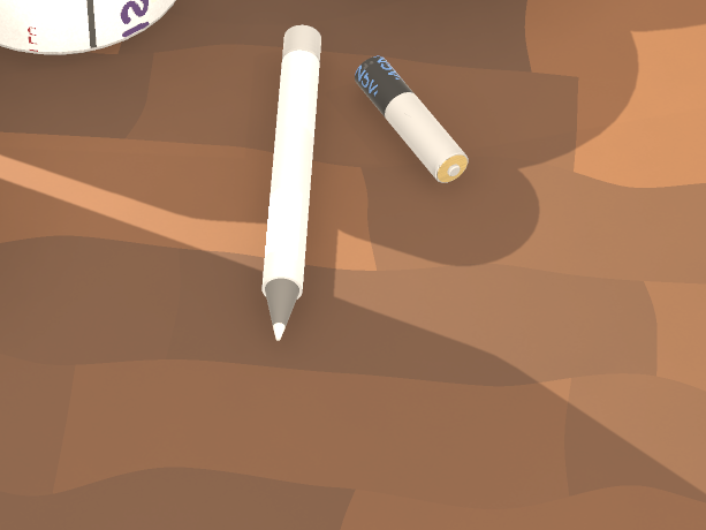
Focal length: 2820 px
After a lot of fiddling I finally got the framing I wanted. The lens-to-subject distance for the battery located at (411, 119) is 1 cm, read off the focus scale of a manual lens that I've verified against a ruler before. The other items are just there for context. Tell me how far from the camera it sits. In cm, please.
Roughly 77.2 cm. The 1 cm figure must have the wrong number or unit.
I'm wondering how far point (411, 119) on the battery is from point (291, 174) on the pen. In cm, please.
3.9 cm
